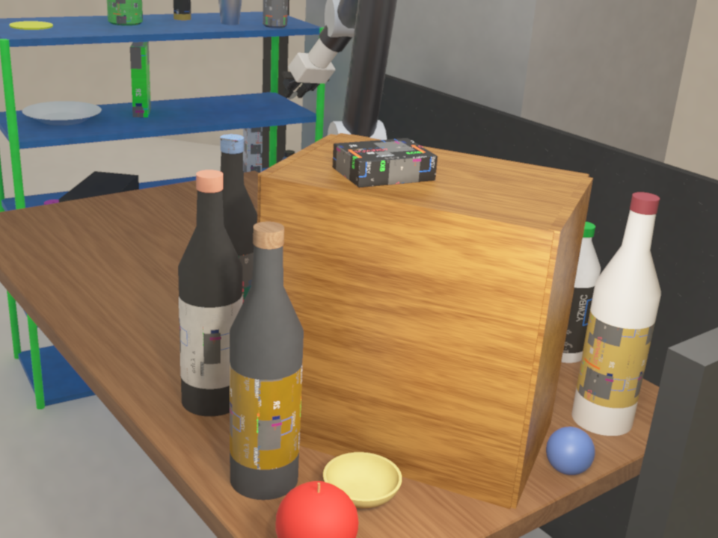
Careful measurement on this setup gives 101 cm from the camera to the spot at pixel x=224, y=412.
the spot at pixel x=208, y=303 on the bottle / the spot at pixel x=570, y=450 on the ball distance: 40 cm
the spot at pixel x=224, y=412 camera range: 101 cm
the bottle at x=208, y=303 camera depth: 95 cm
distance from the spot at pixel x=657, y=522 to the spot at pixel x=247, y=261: 74 cm
